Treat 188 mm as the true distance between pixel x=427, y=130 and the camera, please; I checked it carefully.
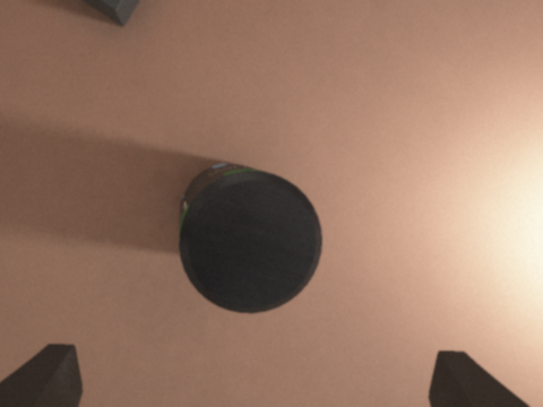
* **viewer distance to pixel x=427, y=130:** 188 mm
